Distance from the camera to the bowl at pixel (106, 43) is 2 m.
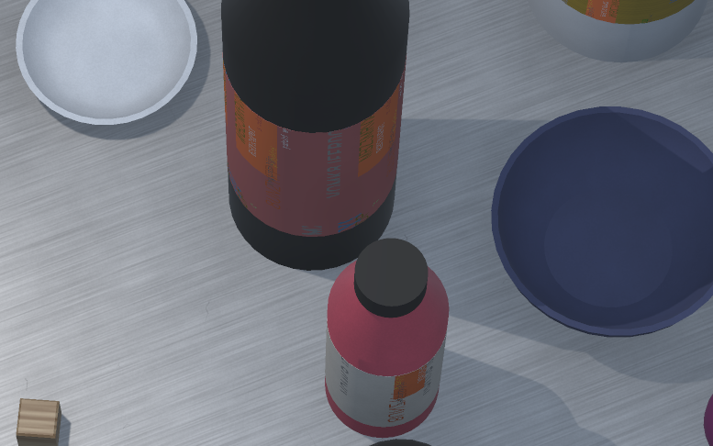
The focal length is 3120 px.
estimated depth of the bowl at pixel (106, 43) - 2 m.
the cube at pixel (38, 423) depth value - 1.9 m.
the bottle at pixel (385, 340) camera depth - 1.8 m.
